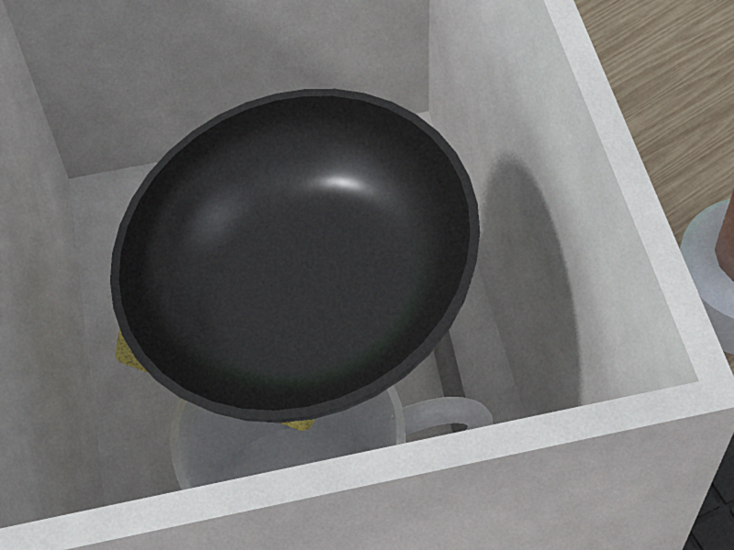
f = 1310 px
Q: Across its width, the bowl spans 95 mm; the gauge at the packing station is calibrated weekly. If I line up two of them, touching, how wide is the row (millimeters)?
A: 190
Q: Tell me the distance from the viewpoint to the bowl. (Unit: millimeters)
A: 351
